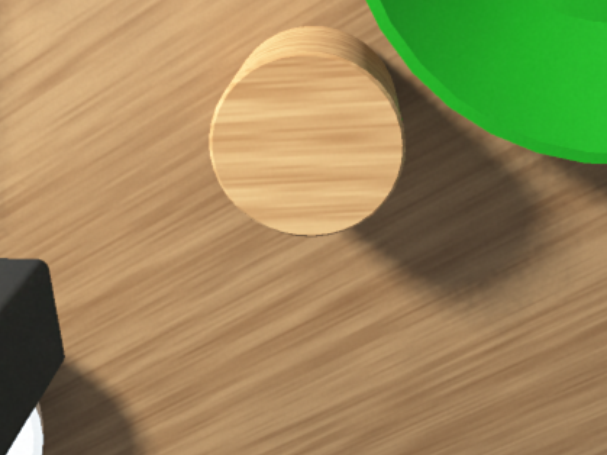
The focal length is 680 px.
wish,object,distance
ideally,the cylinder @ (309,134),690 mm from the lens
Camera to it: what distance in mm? 160 mm.
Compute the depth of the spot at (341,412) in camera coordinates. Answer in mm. 242 mm.
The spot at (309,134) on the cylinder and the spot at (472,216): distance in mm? 71 mm.
